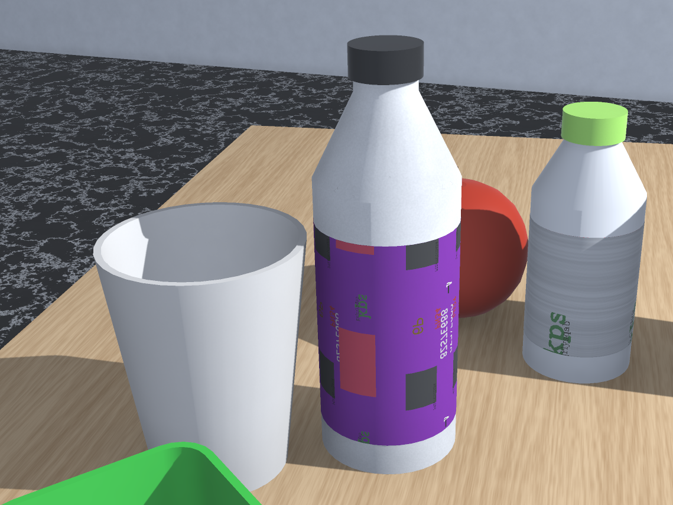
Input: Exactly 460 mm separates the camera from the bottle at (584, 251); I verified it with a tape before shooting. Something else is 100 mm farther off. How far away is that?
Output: 560 mm
